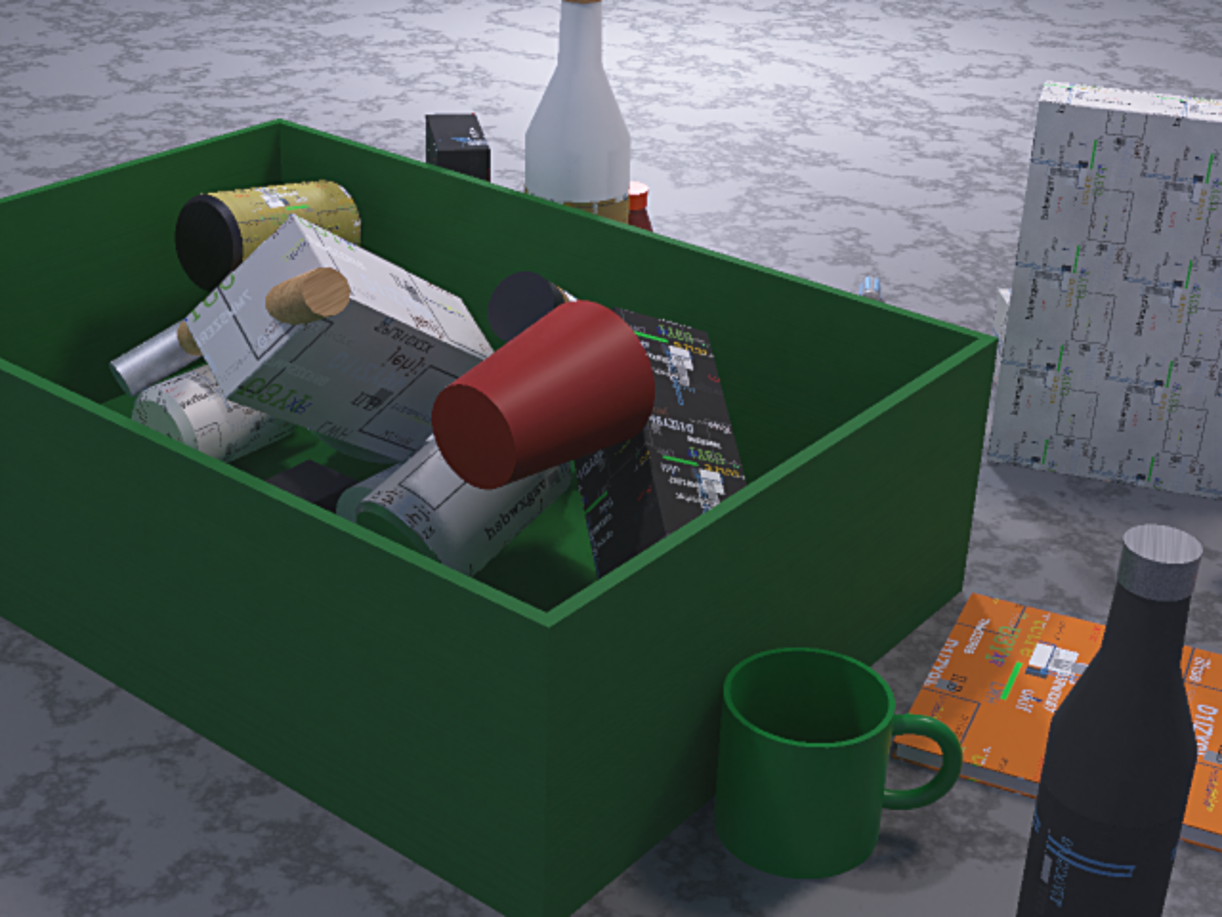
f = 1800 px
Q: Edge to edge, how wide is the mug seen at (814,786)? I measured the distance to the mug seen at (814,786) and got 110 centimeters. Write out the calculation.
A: Depth ~ 110.0 cm (your figure)
Opposite edges: (718, 757), (960, 775)
Apparent size = sqrt((960 - 718)**2 + (775 - 757)**2) = 243 px
Physical size = depth * apparent size / focal length = 110.0 * 243 / 1800 = 14.8 cm
